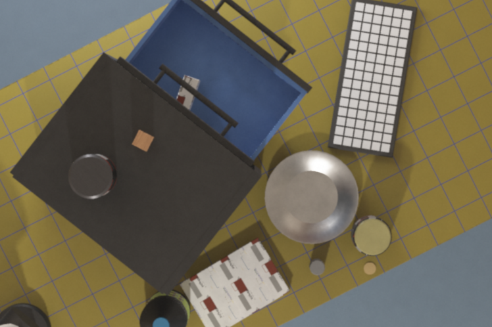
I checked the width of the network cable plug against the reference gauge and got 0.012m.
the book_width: 0.12m
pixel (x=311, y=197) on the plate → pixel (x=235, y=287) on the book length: 0.23m
